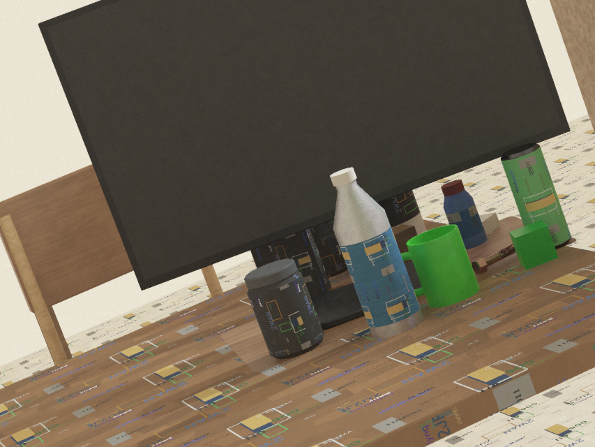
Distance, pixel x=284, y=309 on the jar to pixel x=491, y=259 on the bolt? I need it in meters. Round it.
0.3 m.
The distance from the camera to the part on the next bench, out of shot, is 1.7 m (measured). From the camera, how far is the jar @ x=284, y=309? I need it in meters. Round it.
2.5 m.
